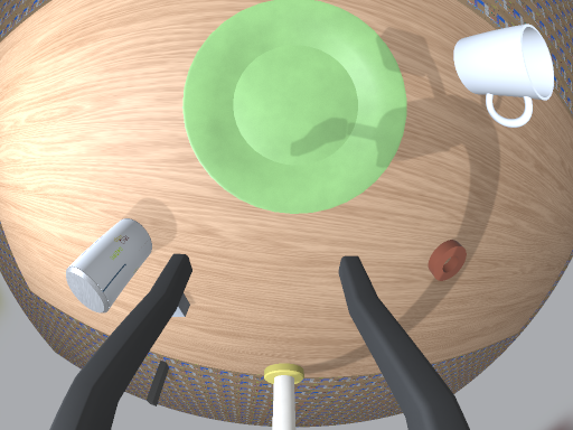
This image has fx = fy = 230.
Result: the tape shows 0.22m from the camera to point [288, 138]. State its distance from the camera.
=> 0.22m
